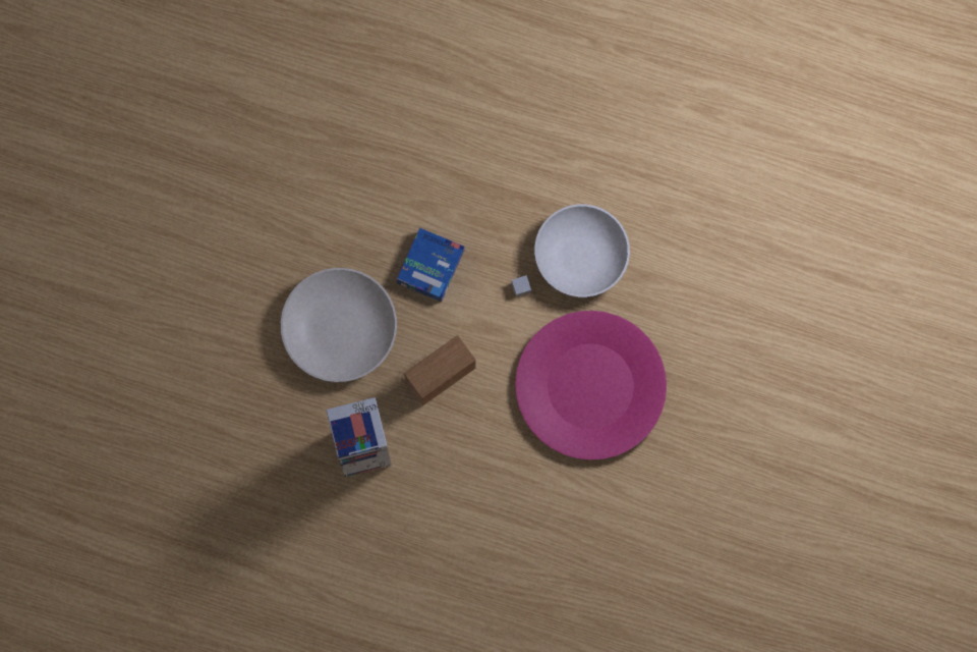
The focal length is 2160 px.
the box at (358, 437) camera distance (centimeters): 291
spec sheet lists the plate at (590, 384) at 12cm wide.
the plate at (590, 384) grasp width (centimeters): 12
